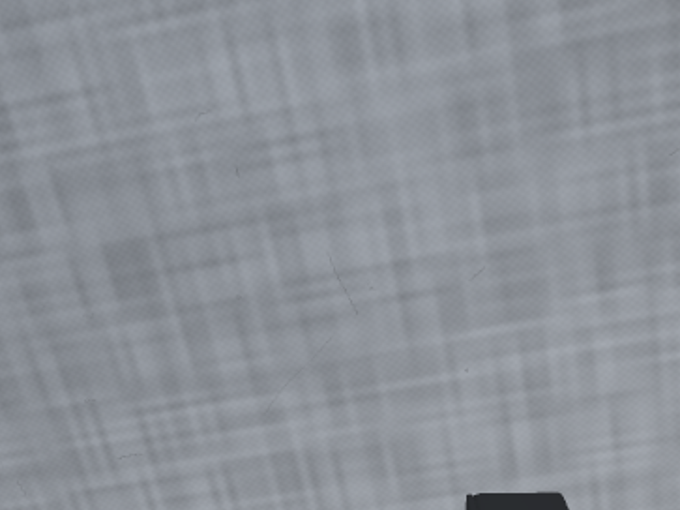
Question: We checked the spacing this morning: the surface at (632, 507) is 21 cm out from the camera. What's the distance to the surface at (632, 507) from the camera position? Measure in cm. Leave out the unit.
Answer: 21

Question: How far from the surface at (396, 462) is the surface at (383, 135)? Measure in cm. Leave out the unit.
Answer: 6.7

